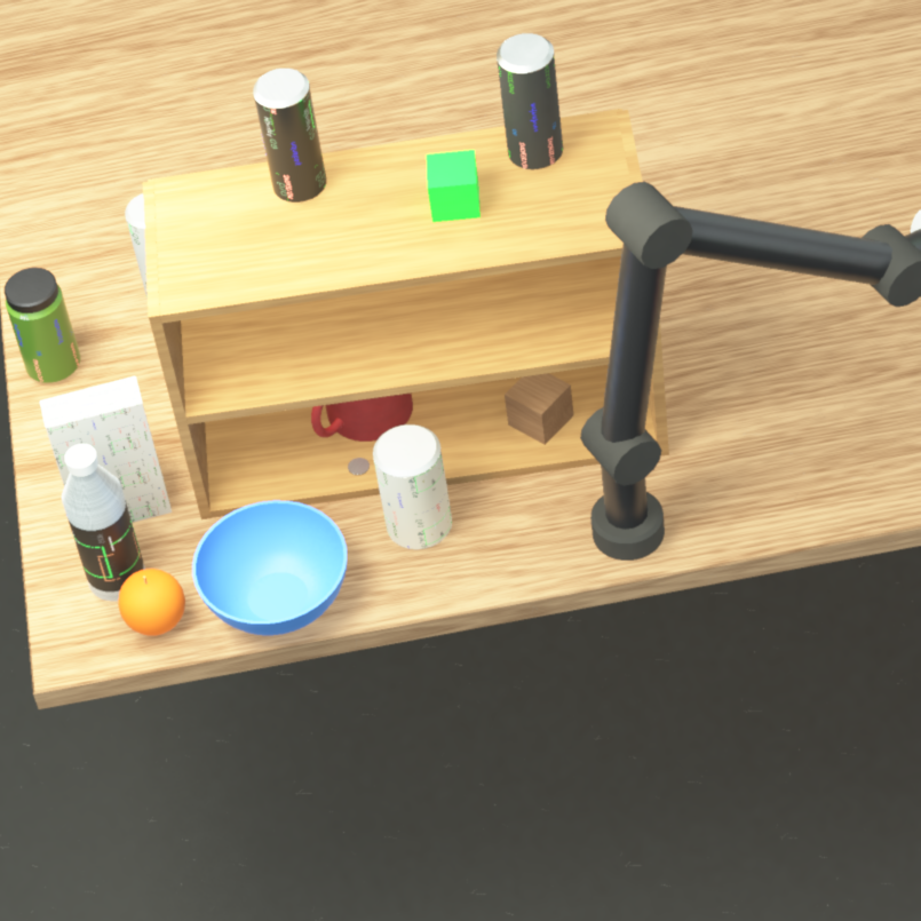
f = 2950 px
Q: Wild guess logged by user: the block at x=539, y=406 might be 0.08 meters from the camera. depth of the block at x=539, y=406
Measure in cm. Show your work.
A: Real size ~ 6.9 cm
Opposite edges: (510, 389), (568, 421)
Apparent size = sqrt((568 - 510)**2 + (421 - 389)**2) = 66 px
Depth = focal length * real size / apparent size = 2950 * 6.9 / 66 = 308.4 cm
